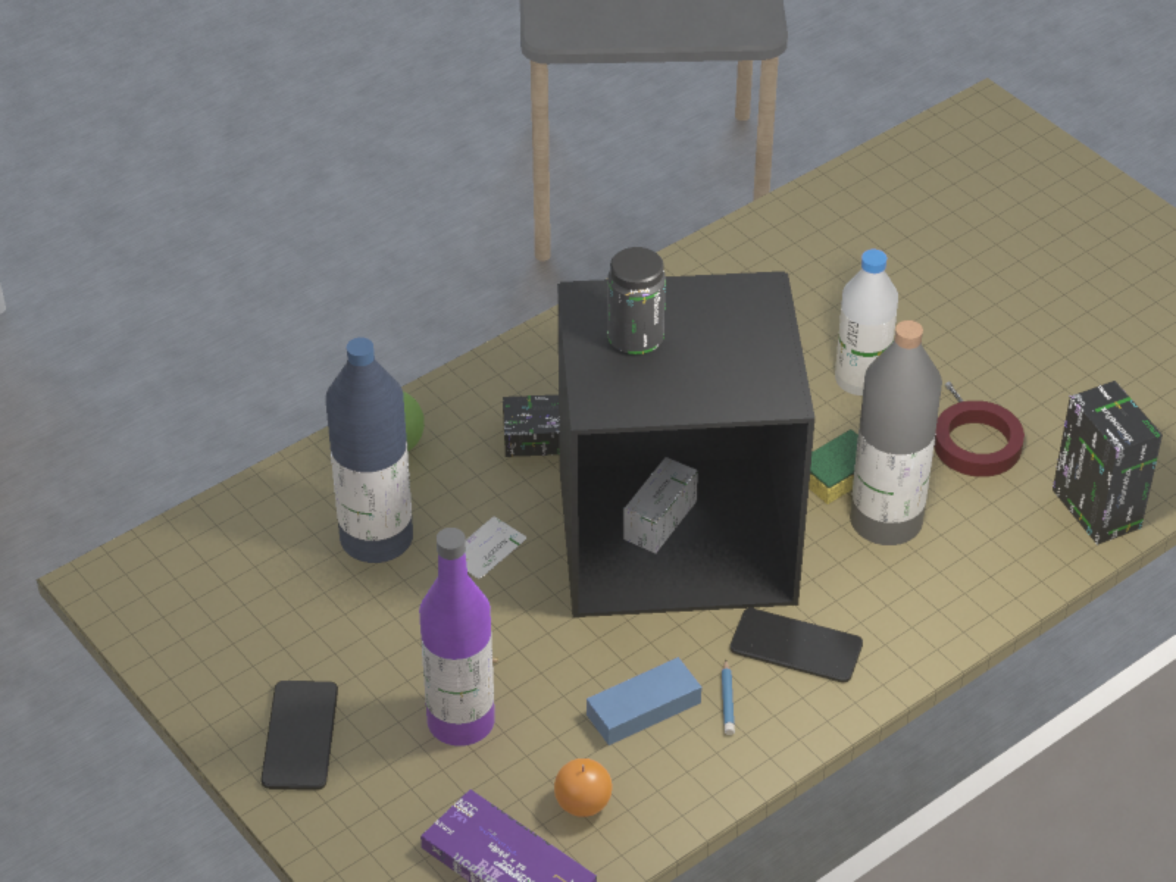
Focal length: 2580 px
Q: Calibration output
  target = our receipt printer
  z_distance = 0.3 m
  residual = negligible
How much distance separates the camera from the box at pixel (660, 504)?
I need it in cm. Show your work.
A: Real span ≈ 11.2 cm
Opposite edges: (631, 542), (688, 468)
Apparent span = √((688 − 631)² + (542 − 468)²) = 93 px
Depth = focal length × real span / apparent span = 2580 × 11.2 / 93 = 310.7 cm
